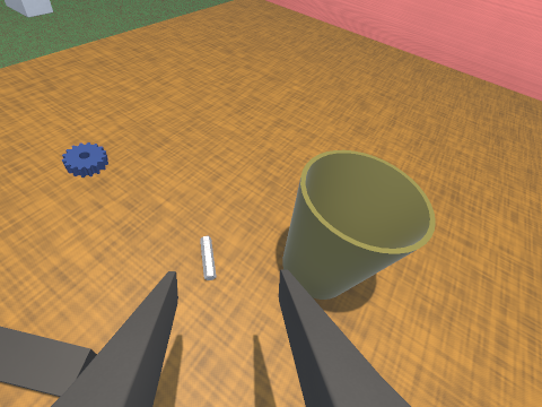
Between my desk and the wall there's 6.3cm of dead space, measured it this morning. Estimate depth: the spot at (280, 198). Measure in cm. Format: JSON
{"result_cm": 28.2}

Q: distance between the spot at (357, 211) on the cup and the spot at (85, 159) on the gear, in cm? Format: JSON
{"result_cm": 24.2}

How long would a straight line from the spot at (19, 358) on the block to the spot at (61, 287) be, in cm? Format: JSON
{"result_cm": 5.2}

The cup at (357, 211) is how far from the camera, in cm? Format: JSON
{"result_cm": 22.5}

